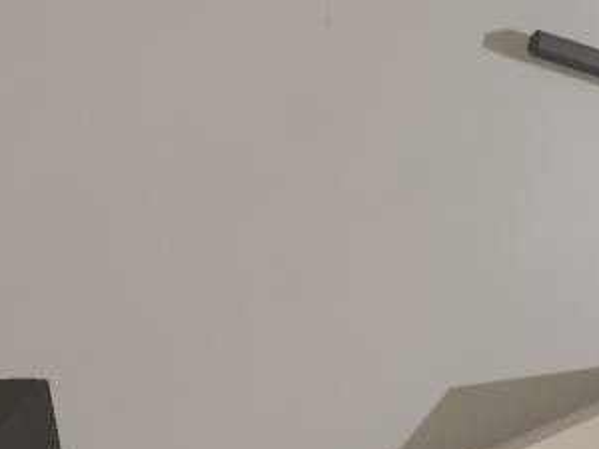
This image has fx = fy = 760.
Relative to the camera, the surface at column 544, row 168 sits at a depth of 6.5 inches.
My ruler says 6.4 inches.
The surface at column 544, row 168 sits 6.4 inches from the camera.
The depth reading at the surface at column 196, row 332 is 6.1 inches.
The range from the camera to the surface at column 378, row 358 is 6.3 inches.
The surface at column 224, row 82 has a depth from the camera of 5.9 inches.
